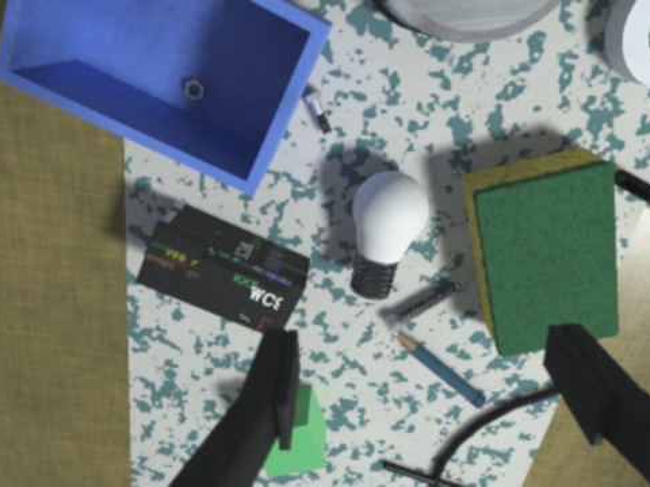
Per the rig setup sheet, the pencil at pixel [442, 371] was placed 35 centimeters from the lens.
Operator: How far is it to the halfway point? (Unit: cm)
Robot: 17.5 centimeters
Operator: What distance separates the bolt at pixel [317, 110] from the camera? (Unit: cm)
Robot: 28.2 centimeters
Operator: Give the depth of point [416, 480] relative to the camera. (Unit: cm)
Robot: 41.1 centimeters
